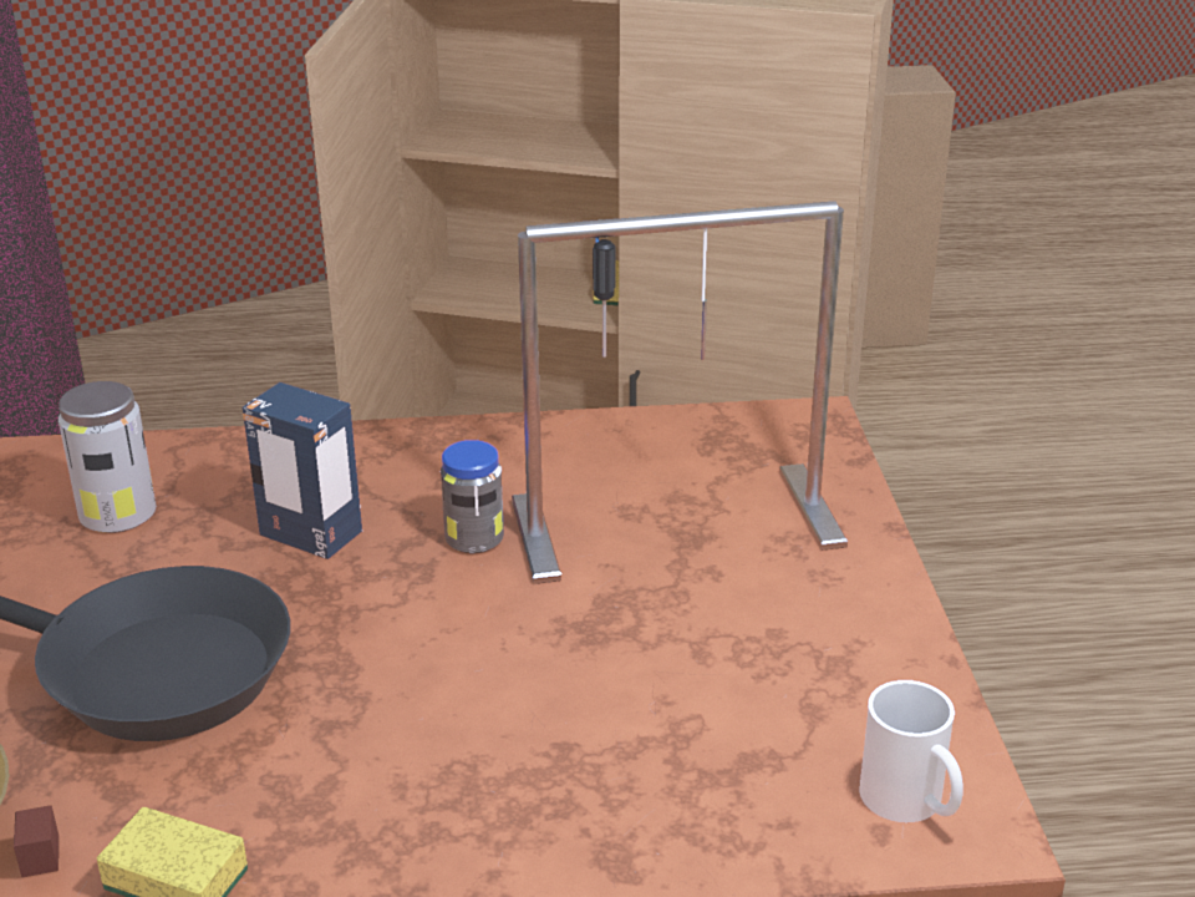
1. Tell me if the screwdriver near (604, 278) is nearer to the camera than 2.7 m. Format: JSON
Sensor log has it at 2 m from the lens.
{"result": true}
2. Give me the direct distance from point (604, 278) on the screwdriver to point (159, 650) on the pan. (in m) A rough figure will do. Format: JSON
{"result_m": 0.7}
